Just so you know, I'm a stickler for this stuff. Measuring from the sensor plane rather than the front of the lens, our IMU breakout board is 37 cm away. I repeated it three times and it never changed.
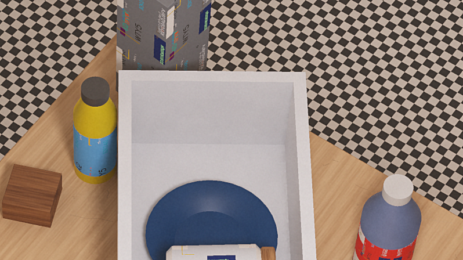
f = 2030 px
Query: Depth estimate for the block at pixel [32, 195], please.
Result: ~218 cm
